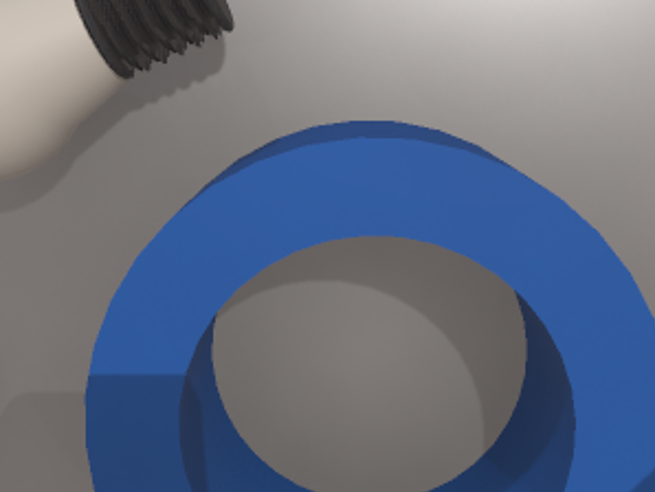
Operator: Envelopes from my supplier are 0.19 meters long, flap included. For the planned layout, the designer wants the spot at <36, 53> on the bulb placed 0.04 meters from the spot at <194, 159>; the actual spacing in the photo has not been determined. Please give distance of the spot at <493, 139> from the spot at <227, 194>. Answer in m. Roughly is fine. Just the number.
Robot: 0.07
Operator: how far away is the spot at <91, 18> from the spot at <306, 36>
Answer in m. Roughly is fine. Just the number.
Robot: 0.05
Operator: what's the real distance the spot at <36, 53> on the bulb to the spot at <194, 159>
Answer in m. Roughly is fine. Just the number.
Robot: 0.05
